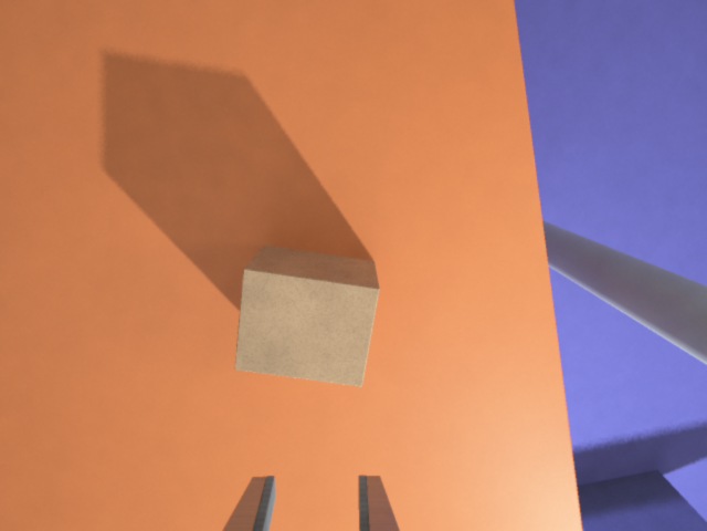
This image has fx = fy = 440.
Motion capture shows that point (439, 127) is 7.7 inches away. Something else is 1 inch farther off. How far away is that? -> 8.7 inches.
